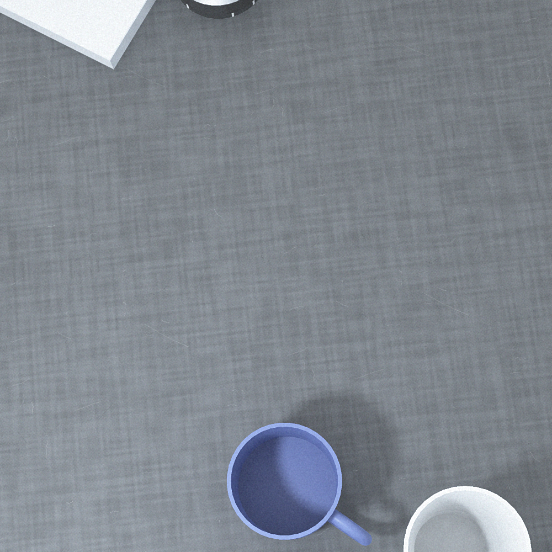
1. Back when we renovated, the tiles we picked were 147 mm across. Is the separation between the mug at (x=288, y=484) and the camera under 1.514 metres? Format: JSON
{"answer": true}
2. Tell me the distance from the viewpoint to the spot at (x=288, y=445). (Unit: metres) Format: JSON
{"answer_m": 0.923}
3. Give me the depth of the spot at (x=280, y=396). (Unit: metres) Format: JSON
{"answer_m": 0.937}
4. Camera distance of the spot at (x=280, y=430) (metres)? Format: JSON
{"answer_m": 0.875}
